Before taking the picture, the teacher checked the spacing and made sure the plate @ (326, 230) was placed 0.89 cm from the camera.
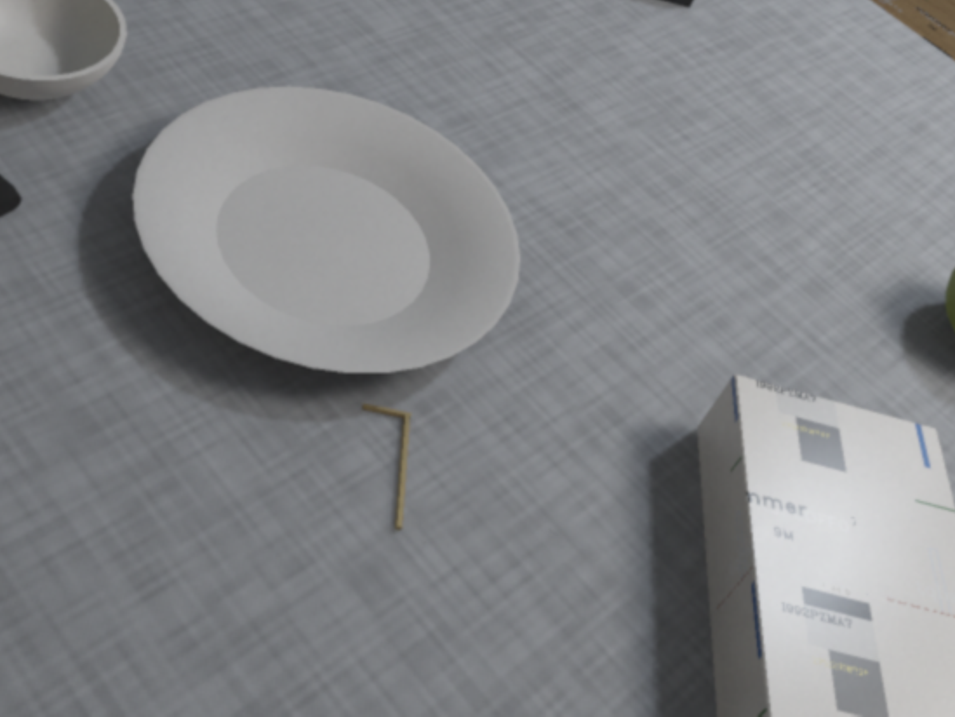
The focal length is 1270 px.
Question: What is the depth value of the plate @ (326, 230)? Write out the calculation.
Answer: 0.89 cm can't be right, so I'll go by the picture.
Physical span ≈ 17.2 cm
Edges: (138, 175), (516, 283)
Apparent span = √((516 − 138)² + (283 − 175)²) = 393 px
Distance = focal length × physical span / apparent span = 1270 × 17.2 / 393 = 55.6 cm
